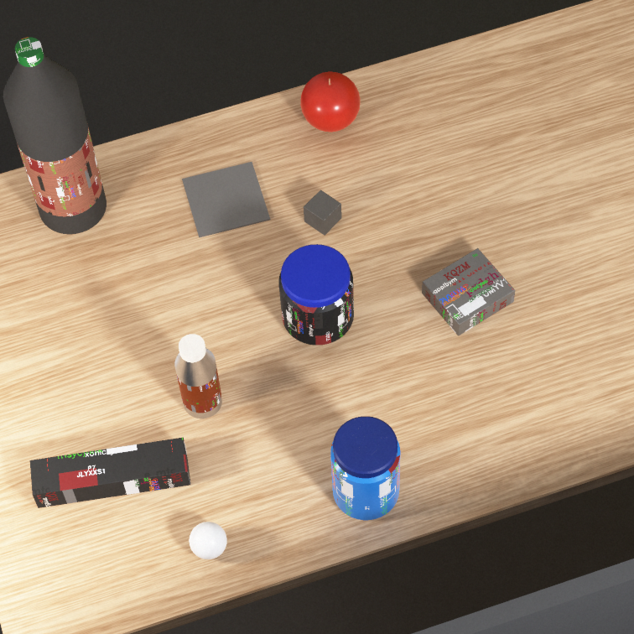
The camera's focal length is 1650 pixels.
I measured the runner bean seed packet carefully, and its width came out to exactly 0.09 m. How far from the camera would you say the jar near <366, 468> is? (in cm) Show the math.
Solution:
Physical span ≈ 7.5 cm
Edge pixels: (331, 467), (399, 467)
Apparent span = 399 - 331 = 68 px
Depth = focal length × physical span / apparent span = 1650 × 7.5 / 68 = 182.0 cm
